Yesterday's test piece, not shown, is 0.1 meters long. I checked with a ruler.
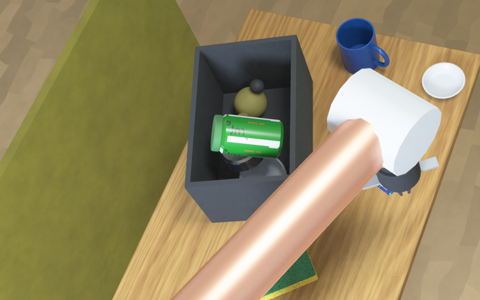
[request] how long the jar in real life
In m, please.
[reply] 0.13
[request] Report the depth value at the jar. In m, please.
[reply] 1.45
